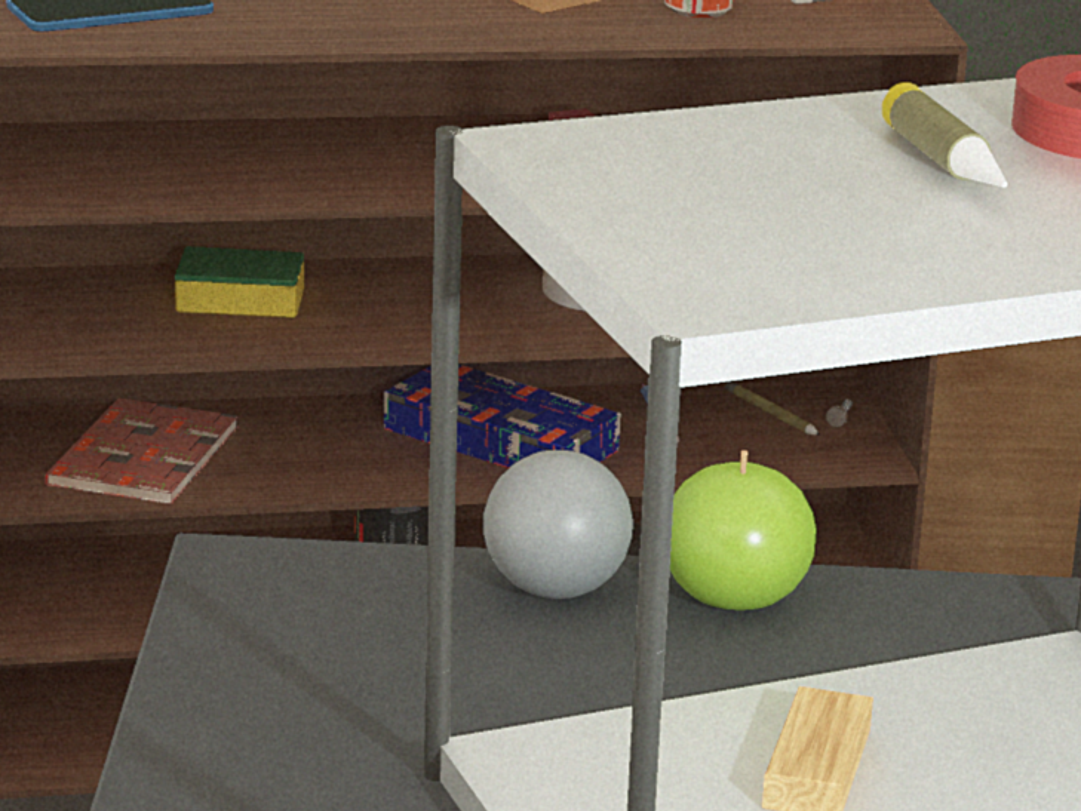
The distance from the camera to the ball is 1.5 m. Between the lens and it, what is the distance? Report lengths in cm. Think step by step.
Distance = 150.0 cm (from the question)
There's nothing to calculate: the depth is 150.0 cm.
